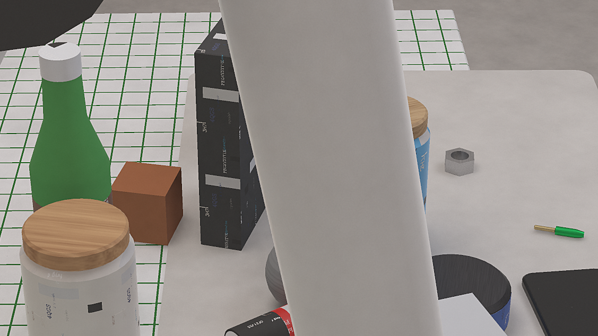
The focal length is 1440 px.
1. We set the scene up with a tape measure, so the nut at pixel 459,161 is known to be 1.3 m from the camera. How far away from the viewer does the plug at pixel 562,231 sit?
roughly 1.213 m
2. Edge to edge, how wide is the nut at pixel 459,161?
roughly 0.026 m
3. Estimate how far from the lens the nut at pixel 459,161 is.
1.3 m
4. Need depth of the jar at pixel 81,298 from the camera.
roughly 0.979 m
